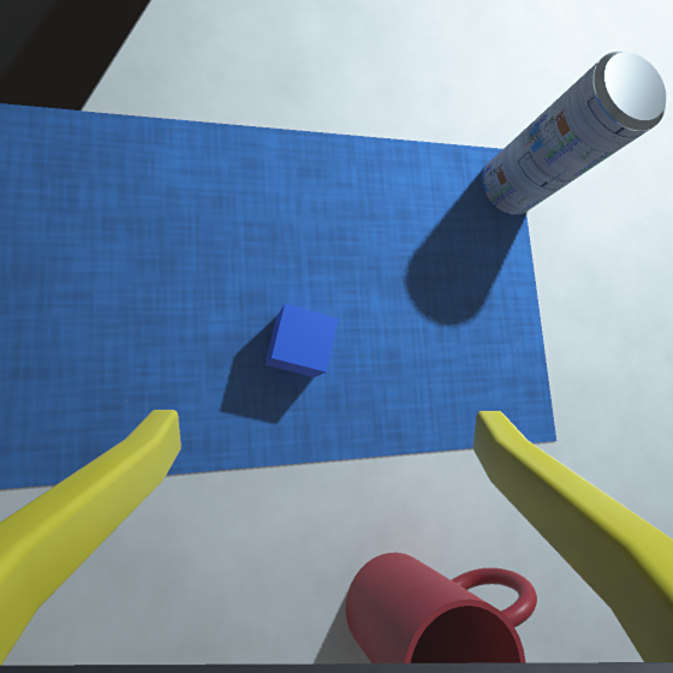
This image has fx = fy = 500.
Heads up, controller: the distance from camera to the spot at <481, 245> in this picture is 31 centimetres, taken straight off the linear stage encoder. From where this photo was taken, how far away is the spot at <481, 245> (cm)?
31

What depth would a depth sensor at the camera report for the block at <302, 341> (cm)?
24.2

